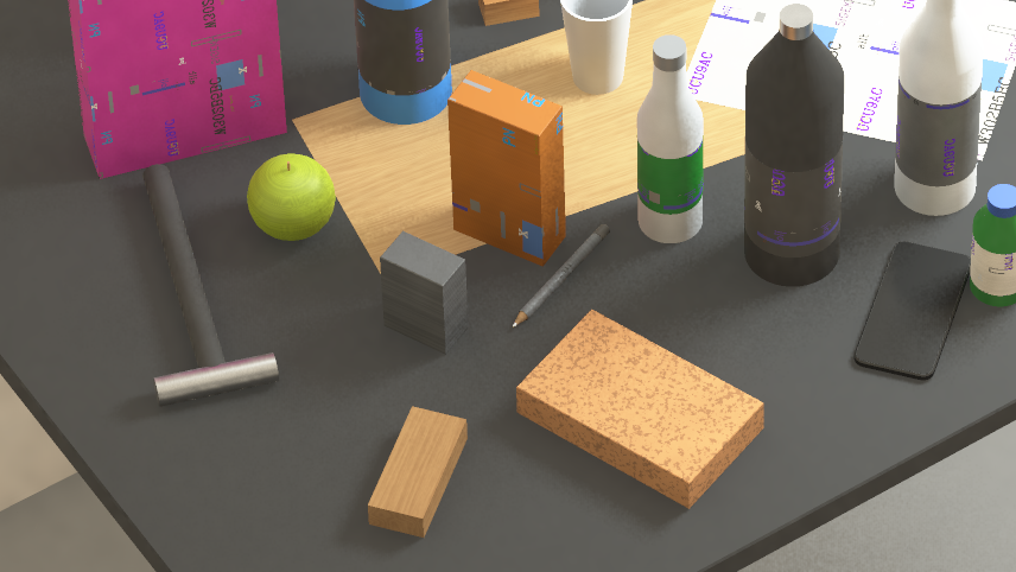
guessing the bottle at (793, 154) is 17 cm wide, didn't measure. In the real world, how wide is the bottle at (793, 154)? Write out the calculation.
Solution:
Depth ≈ 486.8 cm
Edges: (746, 144), (842, 145)
Size in pixels = √((842 - 746)² + (145 - 144)²) = 96 px
Focal length ≈ 5430 px
True size = depth × size in pixels / focal length = 486.8 × 96 / 5430 = 8.6 cm
